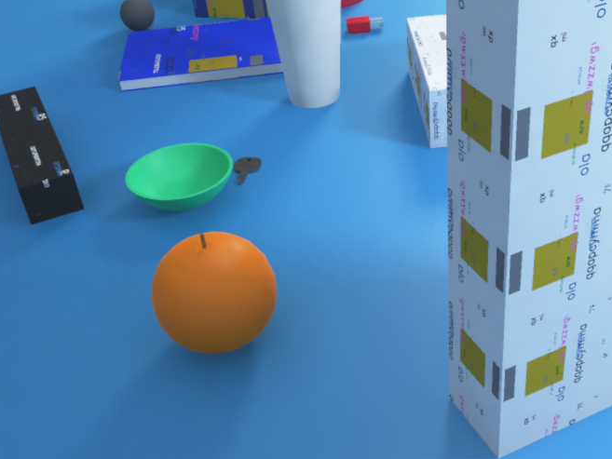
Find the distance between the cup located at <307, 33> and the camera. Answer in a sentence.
Measured from the camera, the cup located at <307, 33> is 782 millimeters away.

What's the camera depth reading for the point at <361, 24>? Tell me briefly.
The point at <361, 24> is at a depth of 962 millimeters.

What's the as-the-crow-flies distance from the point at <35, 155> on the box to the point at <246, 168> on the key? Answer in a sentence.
From the point at <35, 155> on the box to the point at <246, 168> on the key it is 175 millimeters.

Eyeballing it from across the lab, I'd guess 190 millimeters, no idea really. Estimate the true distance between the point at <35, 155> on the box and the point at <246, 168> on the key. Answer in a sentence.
The direct distance between the point at <35, 155> on the box and the point at <246, 168> on the key works out to 175 millimeters.

